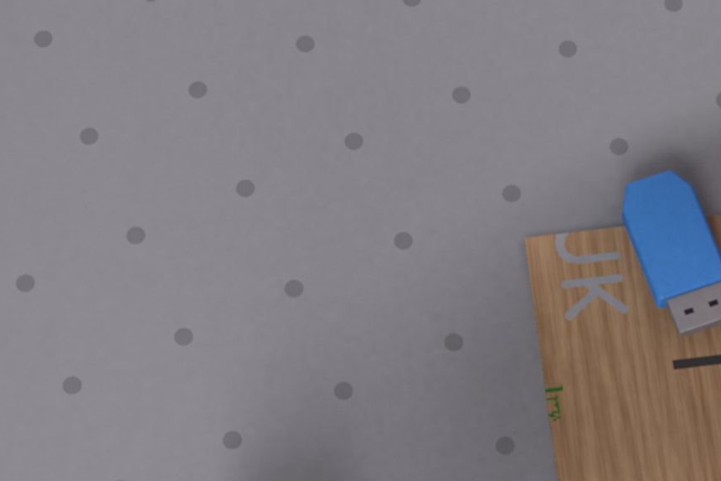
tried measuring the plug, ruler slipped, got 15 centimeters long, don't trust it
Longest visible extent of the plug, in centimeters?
Around 4 centimetres.

